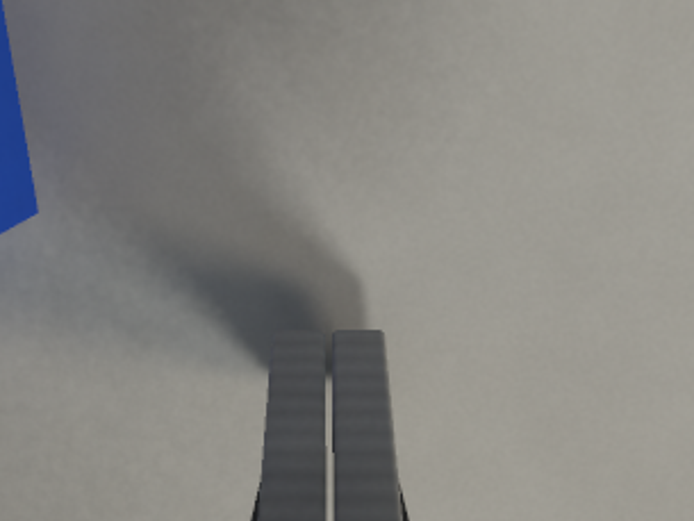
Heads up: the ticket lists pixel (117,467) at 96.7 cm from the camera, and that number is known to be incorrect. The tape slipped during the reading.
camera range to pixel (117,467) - 11.7 cm
